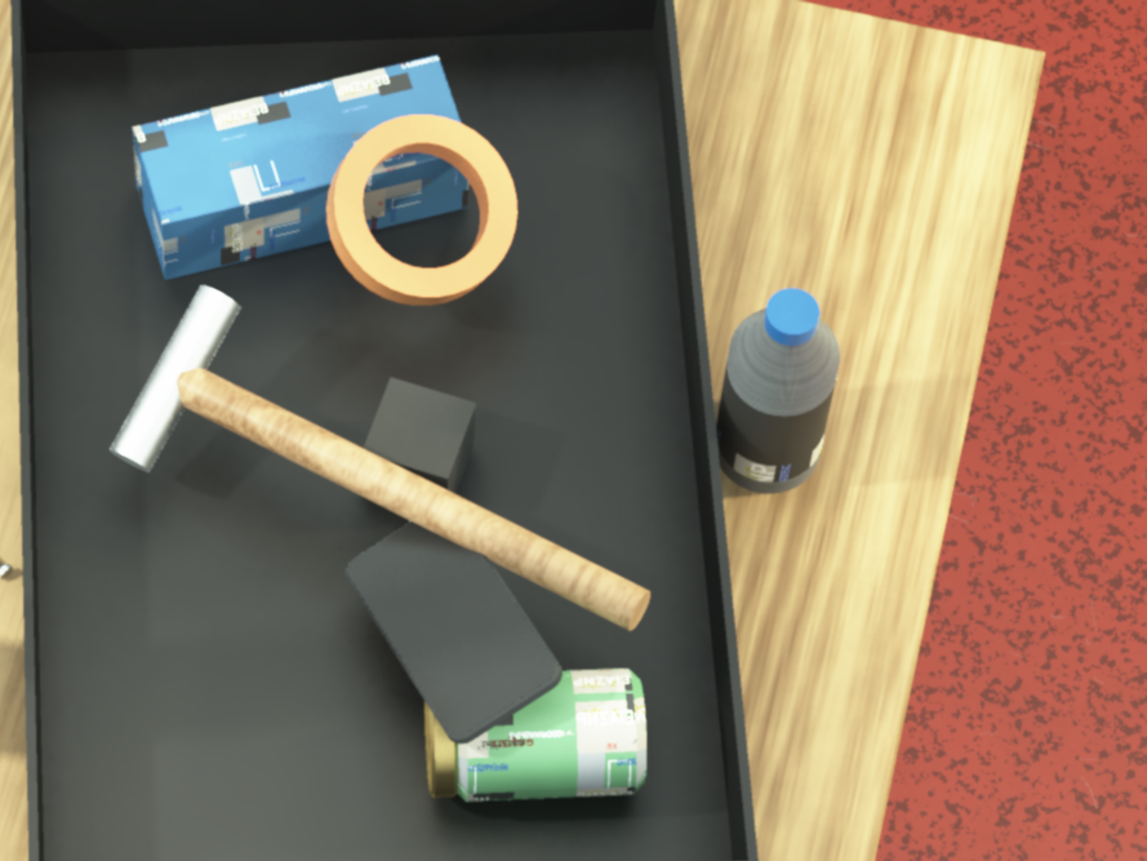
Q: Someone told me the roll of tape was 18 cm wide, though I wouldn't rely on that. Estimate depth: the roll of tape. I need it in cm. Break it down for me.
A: Physical size ≈ 10.9 cm
Endpoints: (349, 152), (494, 268)
Size in the image = √((494 - 349)² + (268 - 152)²) = 186 px
Focal length ≈ 4590 px
Distance = focal length · physical size / size in the image = 4590 · 10.9 / 186 = 269.0 cm
